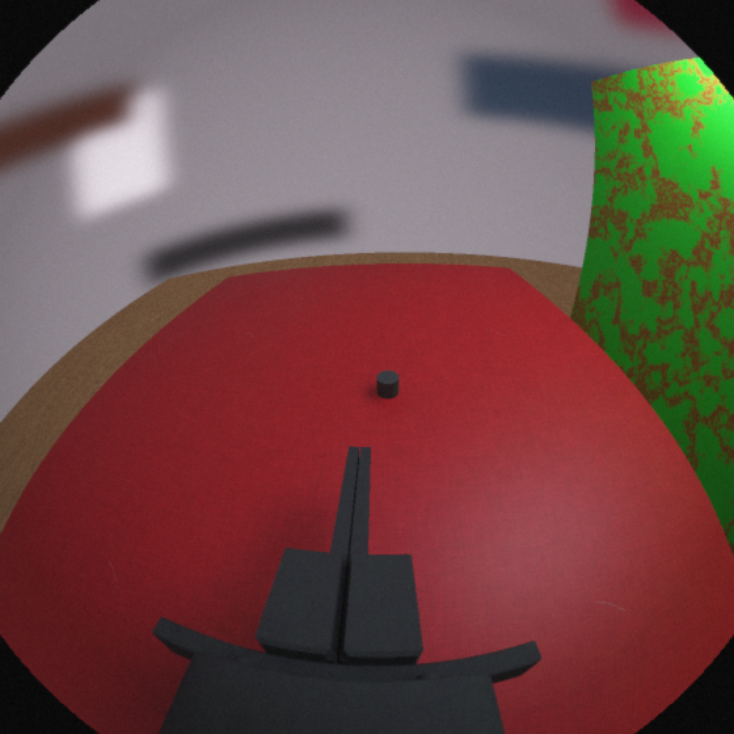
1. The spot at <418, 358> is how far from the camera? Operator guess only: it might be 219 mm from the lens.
280 mm
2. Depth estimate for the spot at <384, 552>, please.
130 mm
